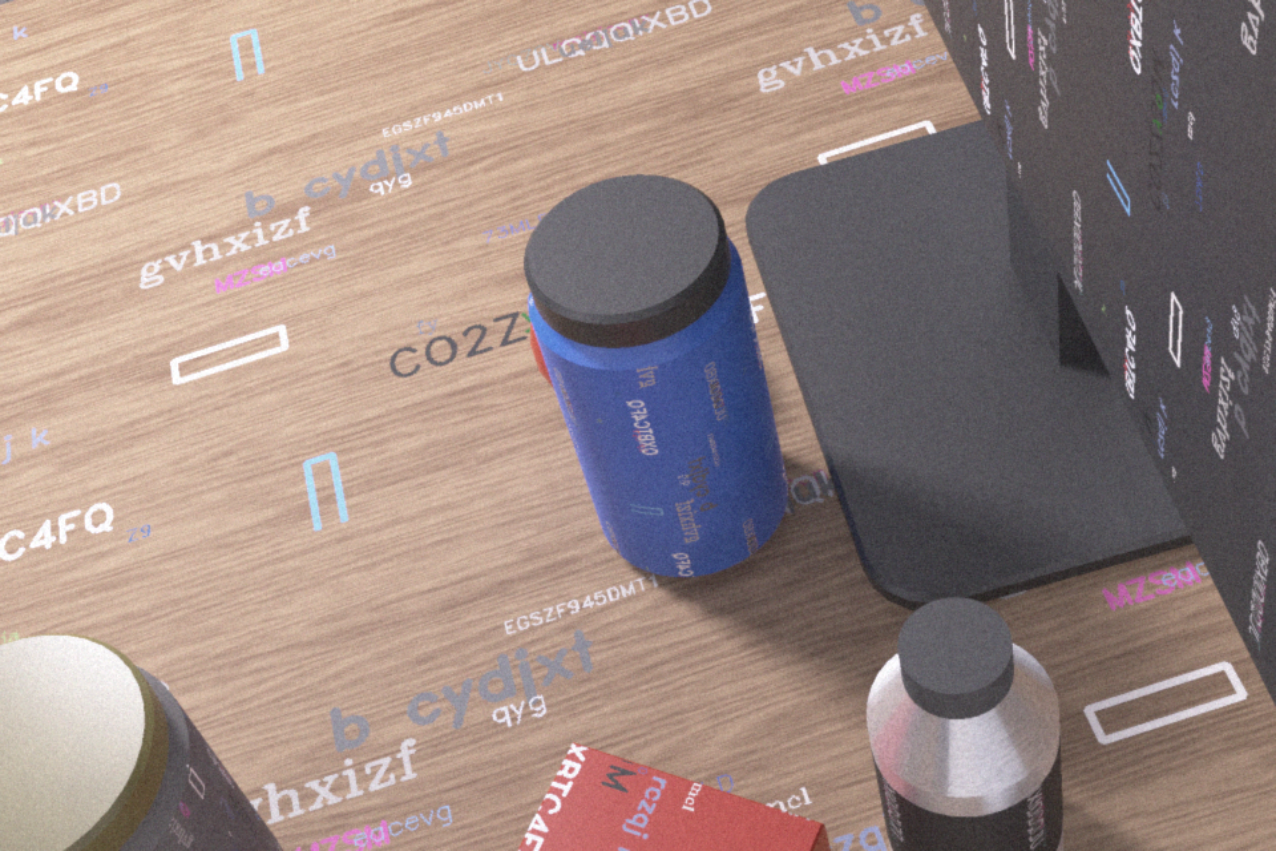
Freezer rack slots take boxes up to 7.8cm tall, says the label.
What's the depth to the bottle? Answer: 50.3cm
